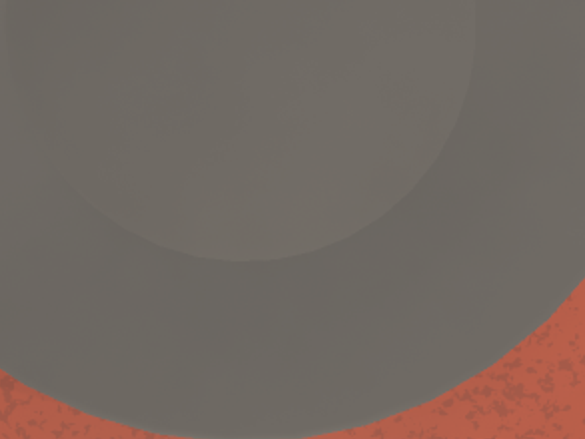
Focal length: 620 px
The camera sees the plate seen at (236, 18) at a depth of 0.2m.
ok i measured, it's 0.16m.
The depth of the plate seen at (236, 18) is 0.16m.
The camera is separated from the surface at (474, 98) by 0.16m.
